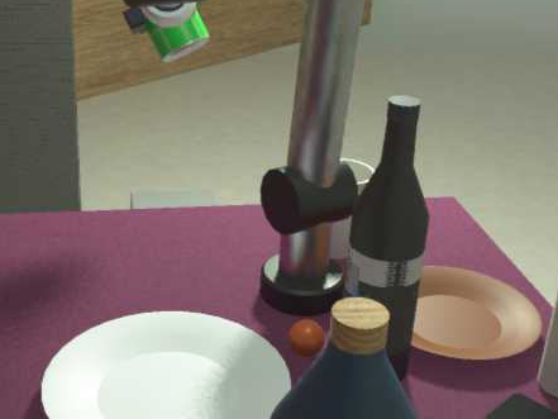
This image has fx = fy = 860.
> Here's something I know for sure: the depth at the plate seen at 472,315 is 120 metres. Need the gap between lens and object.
It looks closer to 1.028 metres, so I'd double-check that 120 metres.
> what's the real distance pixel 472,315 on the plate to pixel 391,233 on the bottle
0.263 metres
